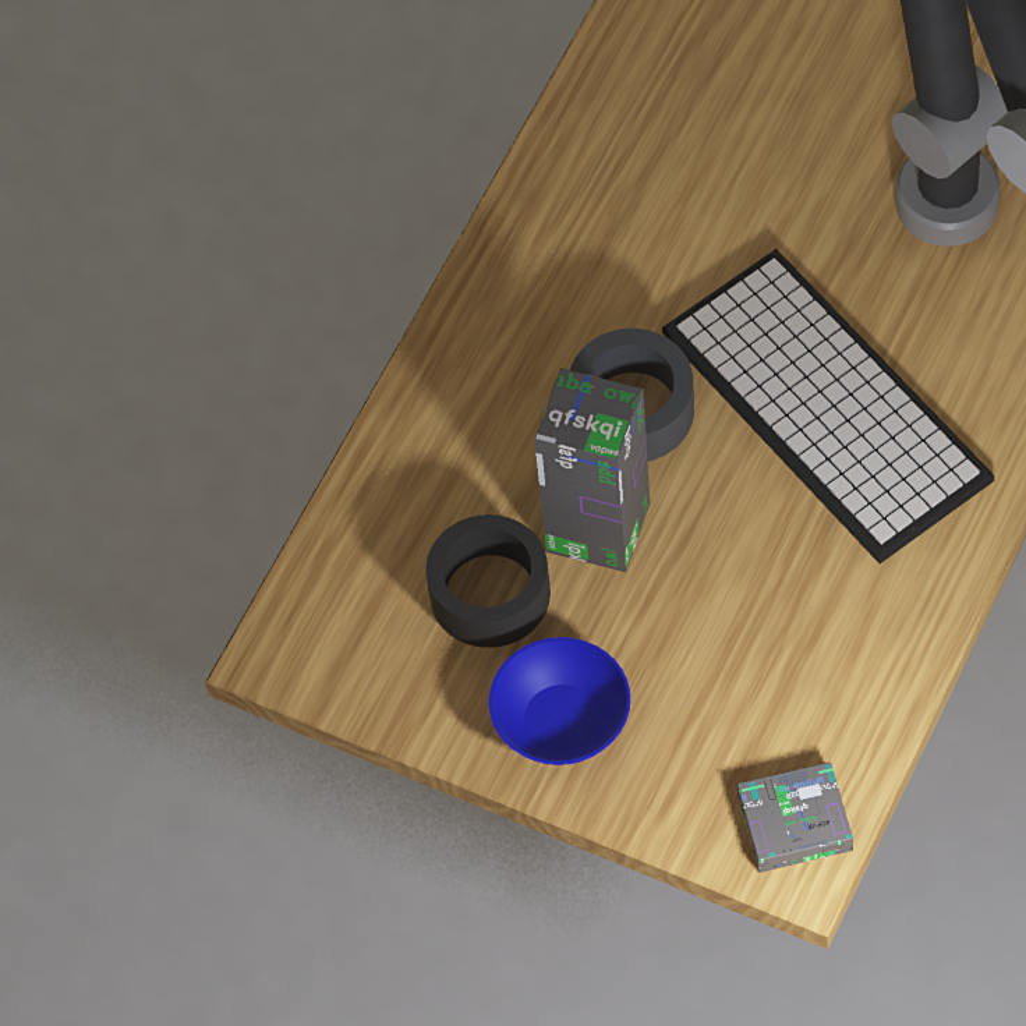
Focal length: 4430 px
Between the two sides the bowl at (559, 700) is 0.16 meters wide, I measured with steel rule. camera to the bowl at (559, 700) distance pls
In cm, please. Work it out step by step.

Real size = 16.0 cm (your figure)
Edges: (498, 731), (622, 669)
Size in pixels = sqrt((622 - 498)**2 + (731 - 669)**2) = 139 px
Depth = focal length * real size / size in pixels = 4430 * 16.0 / 139 = 509.9 cm
